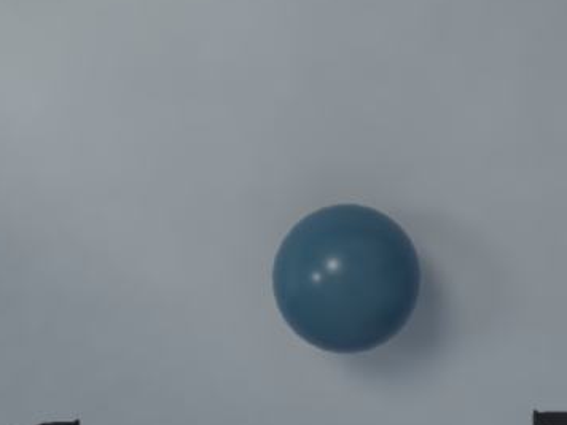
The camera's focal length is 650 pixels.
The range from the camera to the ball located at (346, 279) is 0.256 metres.
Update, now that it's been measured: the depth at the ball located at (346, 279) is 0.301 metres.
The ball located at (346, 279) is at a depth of 0.301 metres.
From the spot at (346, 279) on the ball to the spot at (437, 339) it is 0.109 metres.
